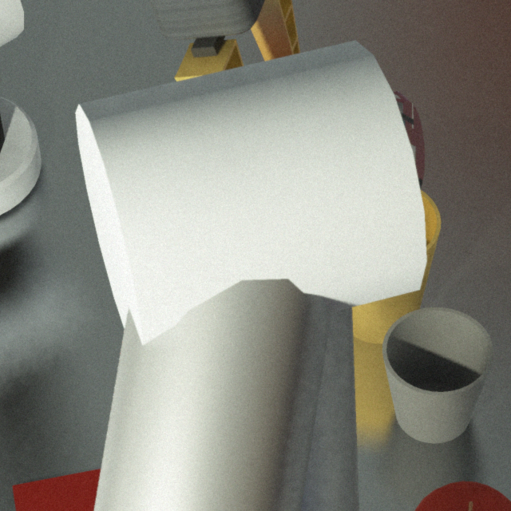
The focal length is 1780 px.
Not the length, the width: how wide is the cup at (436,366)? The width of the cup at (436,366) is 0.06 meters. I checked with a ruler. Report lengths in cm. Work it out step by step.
Physical size = 6.0 cm (given)
Answer: 6.0 cm
